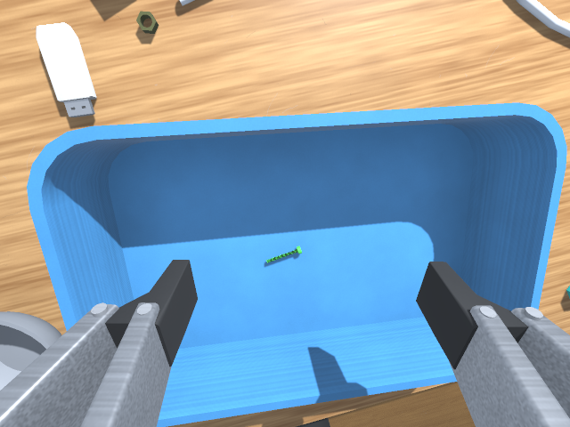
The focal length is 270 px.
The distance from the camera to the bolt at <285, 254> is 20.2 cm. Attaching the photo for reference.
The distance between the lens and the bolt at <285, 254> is 20.2 cm.
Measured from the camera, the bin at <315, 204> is 19.9 cm away.
